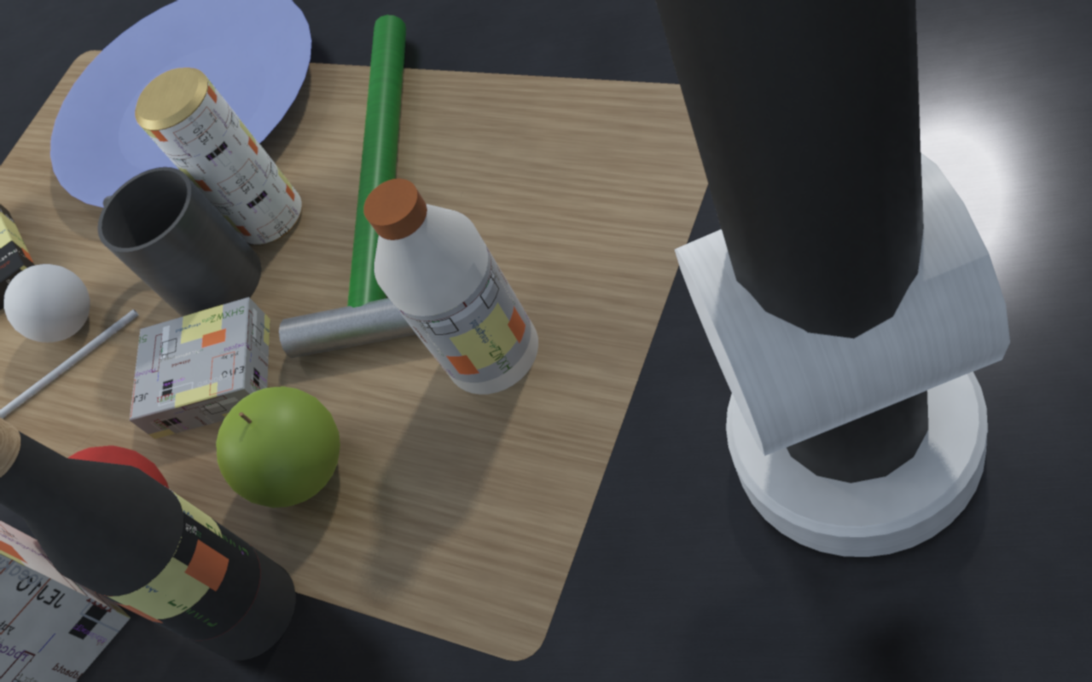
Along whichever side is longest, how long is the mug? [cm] ~10.5 centimetres.
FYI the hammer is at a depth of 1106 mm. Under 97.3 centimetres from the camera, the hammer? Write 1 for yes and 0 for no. 0
